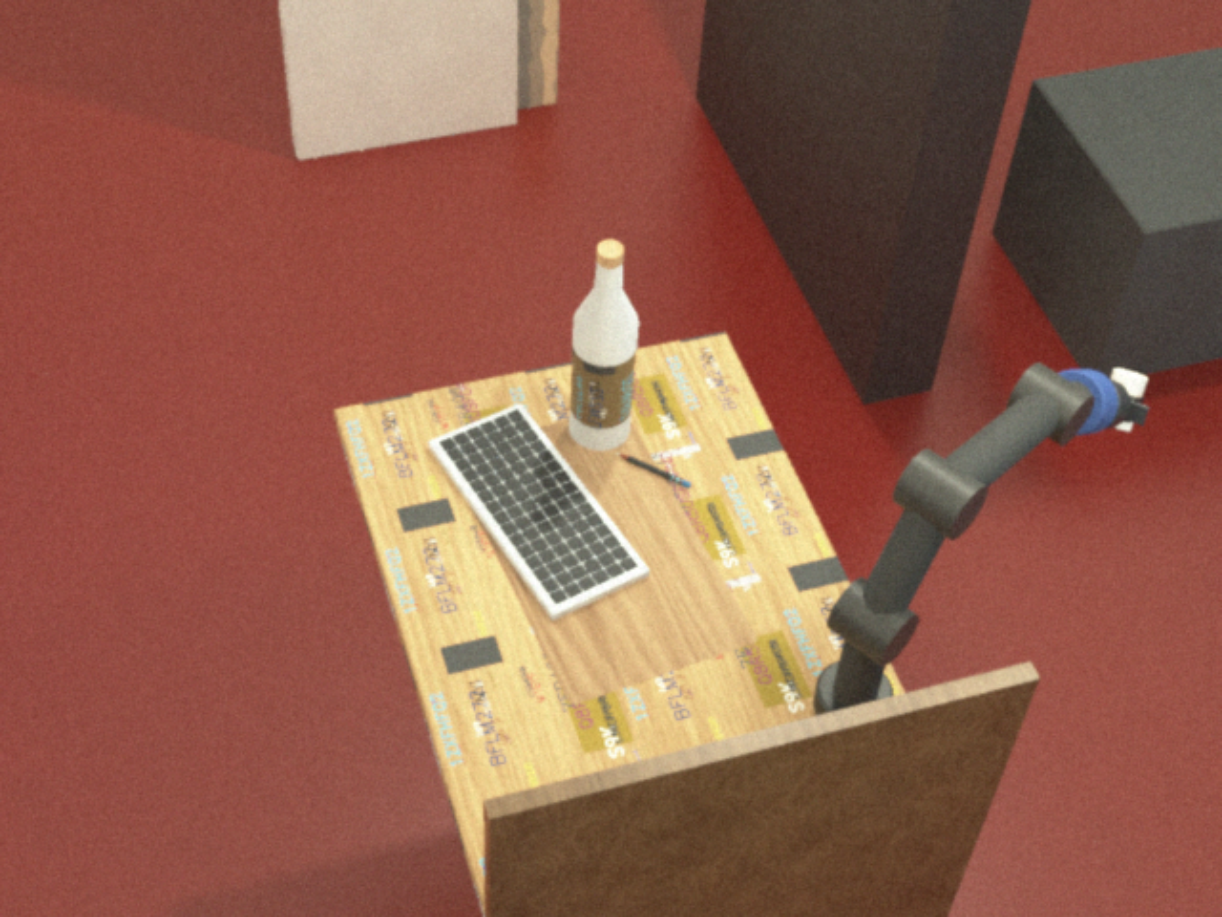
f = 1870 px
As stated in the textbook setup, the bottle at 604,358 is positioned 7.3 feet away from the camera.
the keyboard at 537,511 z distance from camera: 7.4 feet.
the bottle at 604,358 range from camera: 7.3 feet.
